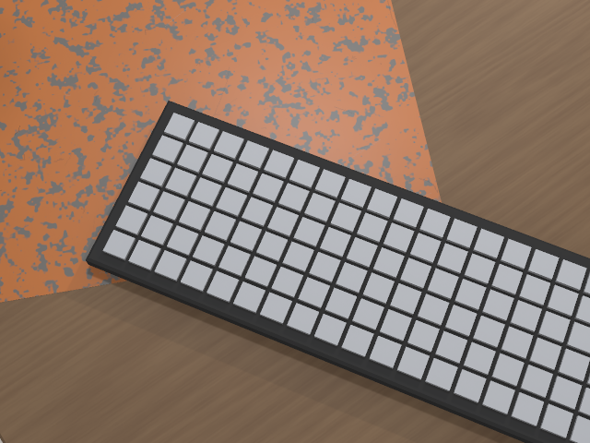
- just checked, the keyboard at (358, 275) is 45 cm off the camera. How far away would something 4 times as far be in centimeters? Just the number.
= 180
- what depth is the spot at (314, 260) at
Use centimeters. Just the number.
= 45.3
